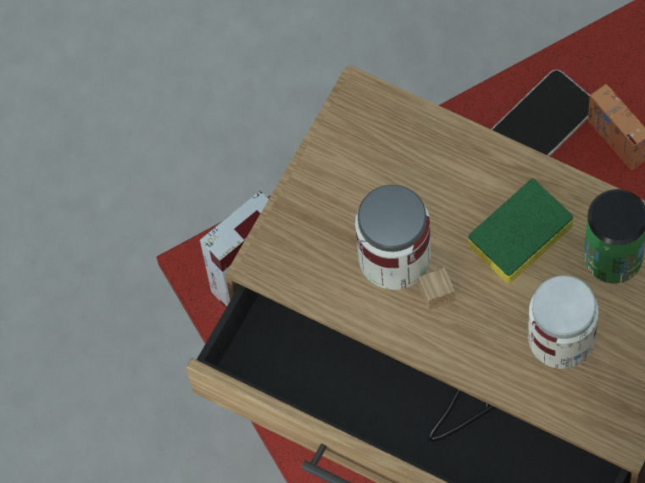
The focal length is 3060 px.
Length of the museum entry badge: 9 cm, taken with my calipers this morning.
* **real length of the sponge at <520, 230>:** 11 cm.
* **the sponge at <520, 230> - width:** 7 cm.
